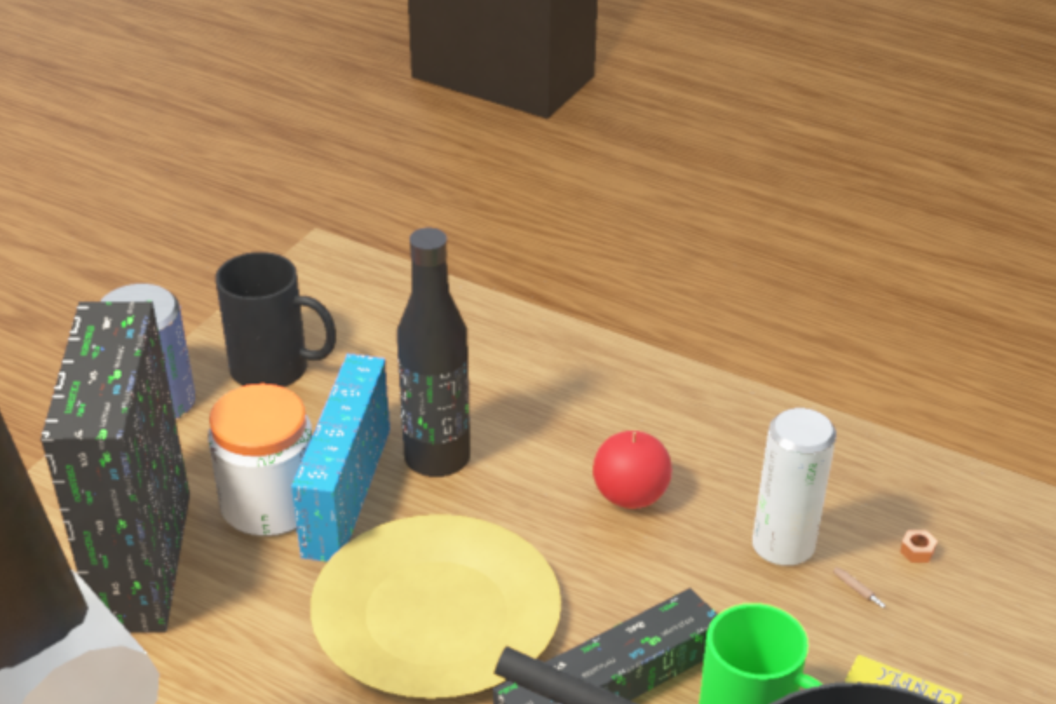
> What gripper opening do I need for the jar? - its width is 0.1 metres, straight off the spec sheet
0.1 metres
